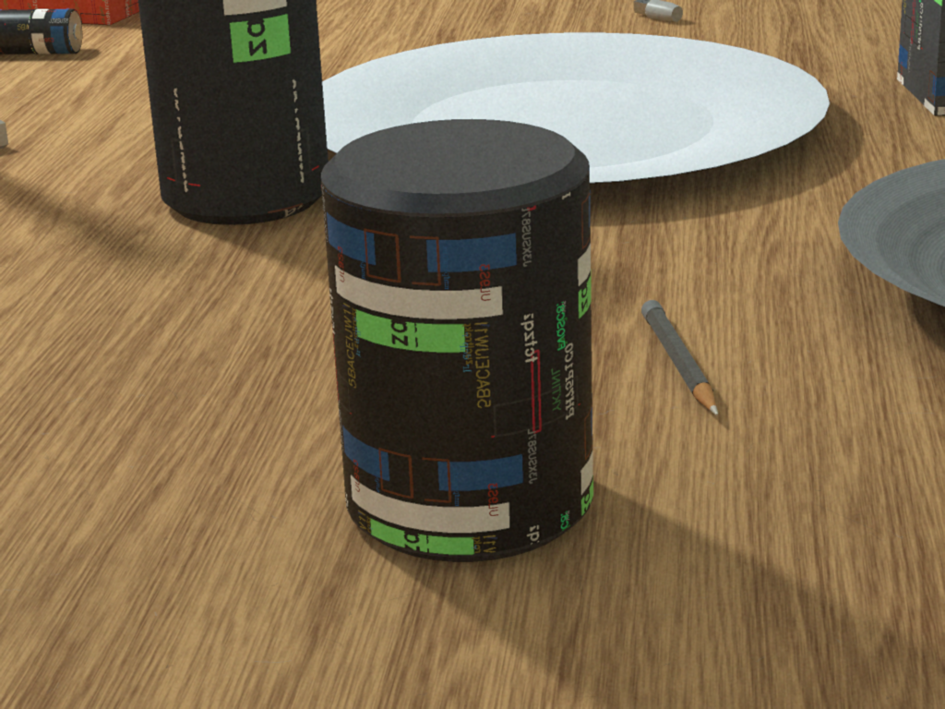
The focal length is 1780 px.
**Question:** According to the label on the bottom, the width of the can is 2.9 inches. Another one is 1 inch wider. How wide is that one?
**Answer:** Going by the figure you gave, it's 3.9 inches.

